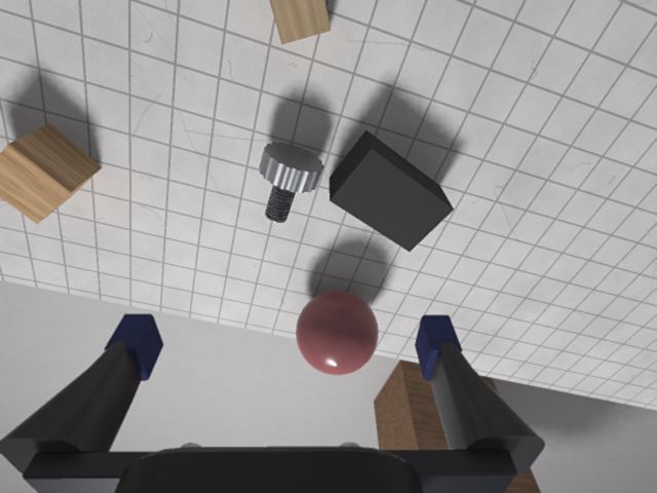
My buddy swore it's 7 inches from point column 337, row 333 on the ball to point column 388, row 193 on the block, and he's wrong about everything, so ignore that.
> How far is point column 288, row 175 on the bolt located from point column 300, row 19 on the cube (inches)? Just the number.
3
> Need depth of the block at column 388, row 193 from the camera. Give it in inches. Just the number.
9
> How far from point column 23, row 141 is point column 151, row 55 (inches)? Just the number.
3
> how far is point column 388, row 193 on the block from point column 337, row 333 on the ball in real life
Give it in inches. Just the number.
4
